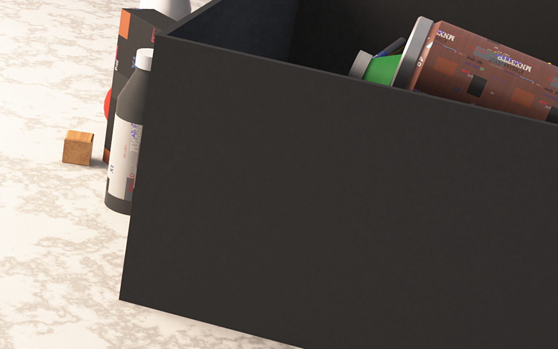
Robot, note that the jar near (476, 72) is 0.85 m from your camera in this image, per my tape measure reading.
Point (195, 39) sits 0.82 m from the camera.
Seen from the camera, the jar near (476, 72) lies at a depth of 0.85 m.
